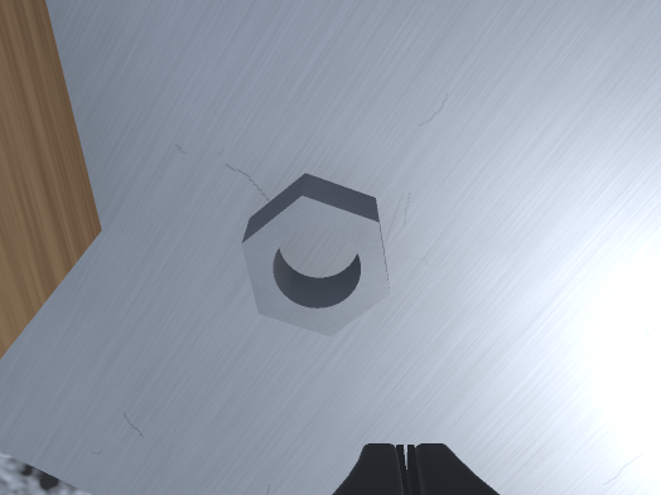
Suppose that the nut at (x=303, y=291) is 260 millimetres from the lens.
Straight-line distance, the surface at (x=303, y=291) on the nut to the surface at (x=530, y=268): 84 millimetres.
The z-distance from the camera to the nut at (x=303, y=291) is 260 millimetres.
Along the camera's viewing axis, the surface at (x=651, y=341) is 282 millimetres out.
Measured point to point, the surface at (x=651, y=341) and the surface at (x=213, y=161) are 178 millimetres apart.
